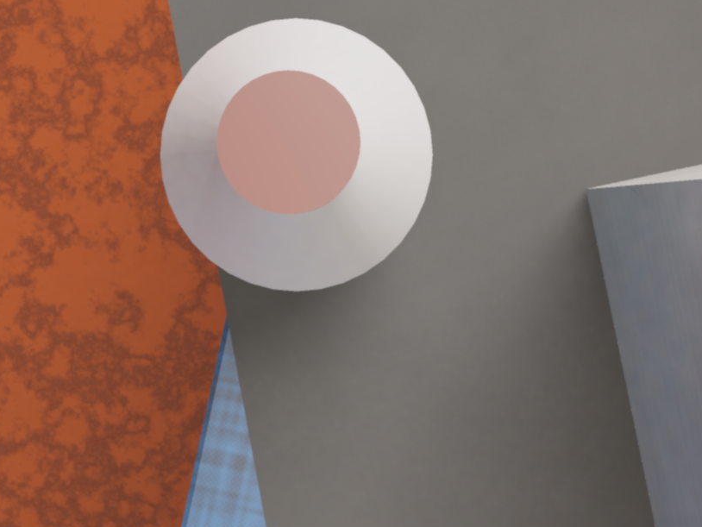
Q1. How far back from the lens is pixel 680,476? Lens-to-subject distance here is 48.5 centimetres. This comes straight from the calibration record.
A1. 48.5 centimetres

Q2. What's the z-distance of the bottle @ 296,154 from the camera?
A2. 30.8 centimetres

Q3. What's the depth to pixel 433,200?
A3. 54.4 centimetres

